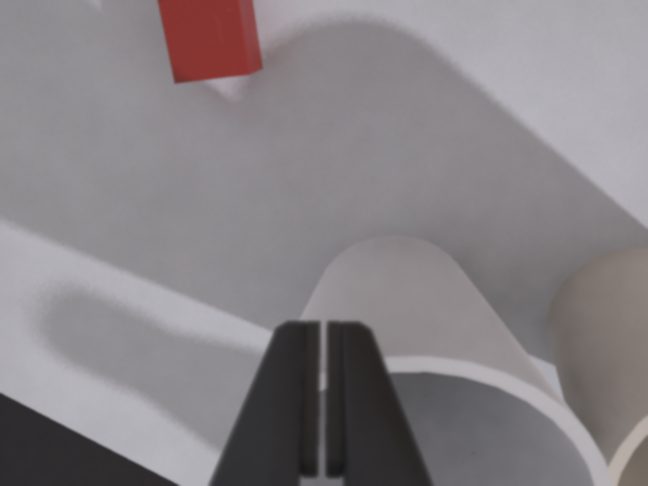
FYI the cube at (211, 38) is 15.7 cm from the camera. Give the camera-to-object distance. 15.7 cm.
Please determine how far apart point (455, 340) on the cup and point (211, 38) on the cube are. 10.4 cm.
